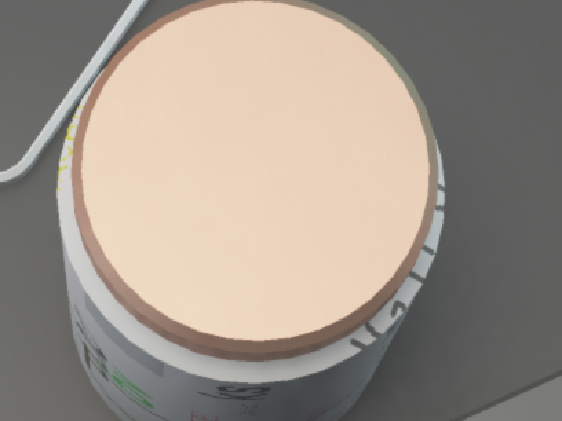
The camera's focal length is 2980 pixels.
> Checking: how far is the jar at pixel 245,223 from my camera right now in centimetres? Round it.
approx. 55 cm
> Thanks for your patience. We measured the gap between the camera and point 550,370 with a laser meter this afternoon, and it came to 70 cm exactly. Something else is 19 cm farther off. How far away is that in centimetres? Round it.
89 cm
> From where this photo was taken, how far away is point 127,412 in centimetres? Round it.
approx. 66 cm
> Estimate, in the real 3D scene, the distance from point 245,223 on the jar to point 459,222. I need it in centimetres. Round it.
approx. 17 cm
